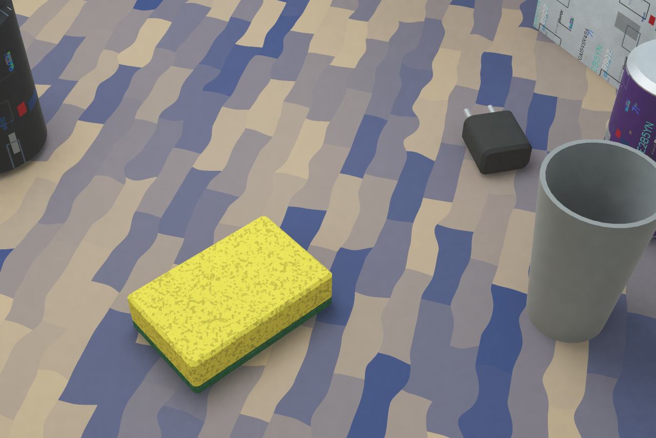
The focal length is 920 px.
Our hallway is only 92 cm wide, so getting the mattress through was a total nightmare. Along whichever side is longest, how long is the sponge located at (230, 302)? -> 10.9 cm
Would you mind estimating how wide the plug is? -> 4 cm
